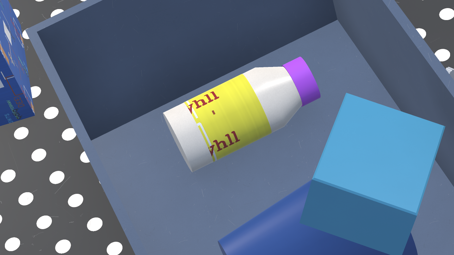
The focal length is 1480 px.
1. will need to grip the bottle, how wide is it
Roughly 4.3 cm
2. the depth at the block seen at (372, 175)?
Roughly 78.8 cm
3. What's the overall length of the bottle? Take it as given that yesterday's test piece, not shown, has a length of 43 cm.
Roughly 9.8 cm
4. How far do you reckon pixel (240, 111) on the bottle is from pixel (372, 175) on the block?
Roughly 16.8 cm
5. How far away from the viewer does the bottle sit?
Roughly 93.8 cm
